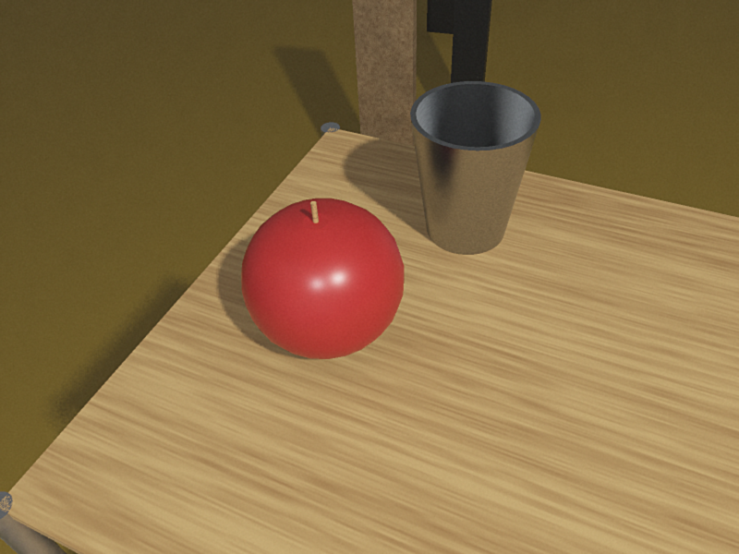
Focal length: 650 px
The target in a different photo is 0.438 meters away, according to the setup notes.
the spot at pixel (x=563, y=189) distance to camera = 0.403 meters
